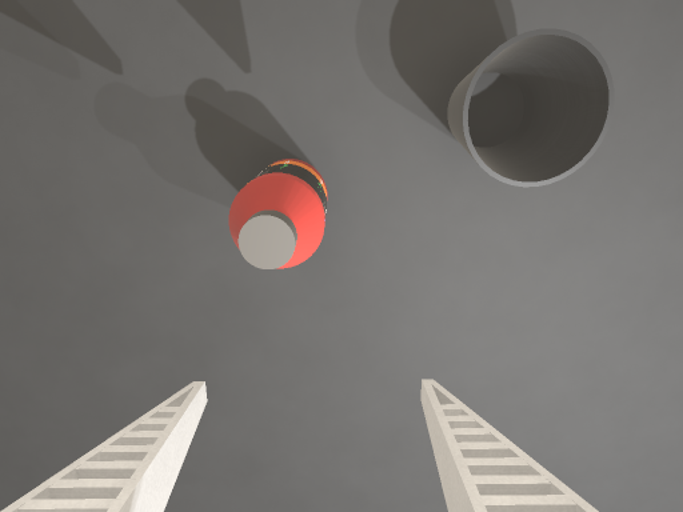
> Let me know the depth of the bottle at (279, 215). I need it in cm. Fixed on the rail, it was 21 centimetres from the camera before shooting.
21
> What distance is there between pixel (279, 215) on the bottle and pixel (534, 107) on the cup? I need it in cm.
19
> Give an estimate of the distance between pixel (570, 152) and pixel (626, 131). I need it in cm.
10.1
